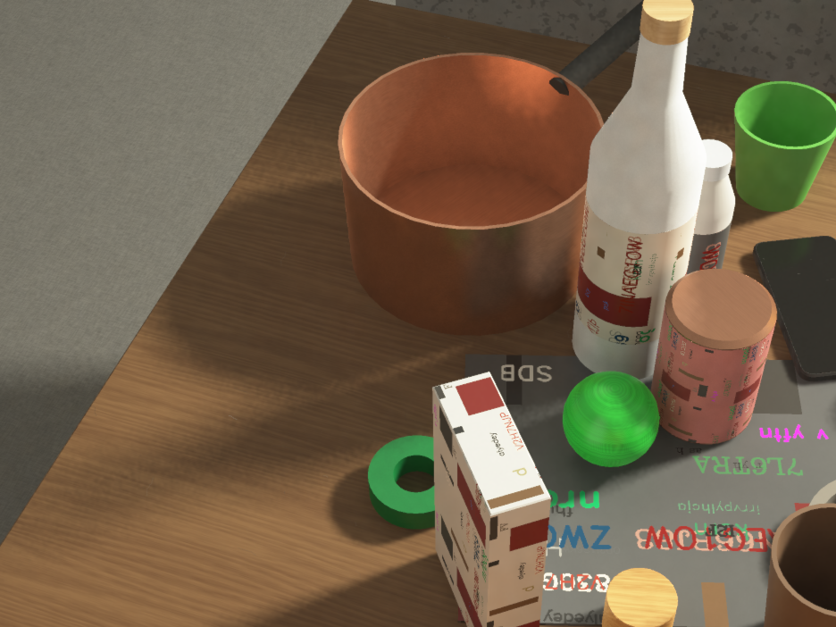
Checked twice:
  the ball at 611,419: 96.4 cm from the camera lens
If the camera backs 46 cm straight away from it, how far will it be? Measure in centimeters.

142.4 cm

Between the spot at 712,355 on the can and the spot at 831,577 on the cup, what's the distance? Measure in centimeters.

16.2 cm

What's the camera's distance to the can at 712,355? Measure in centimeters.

94.5 cm

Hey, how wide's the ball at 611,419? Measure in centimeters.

6.5 cm

